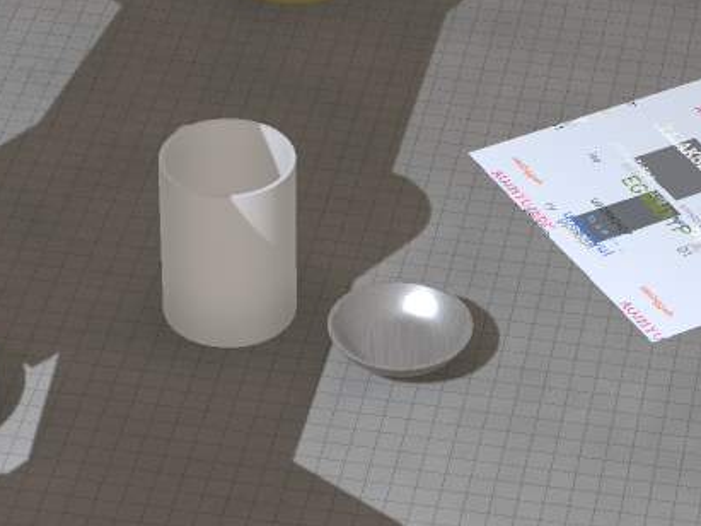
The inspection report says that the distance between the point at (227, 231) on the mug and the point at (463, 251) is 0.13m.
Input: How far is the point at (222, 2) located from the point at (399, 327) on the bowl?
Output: Approximately 0.26m.
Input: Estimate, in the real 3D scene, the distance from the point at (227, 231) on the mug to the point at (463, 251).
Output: 0.13m.
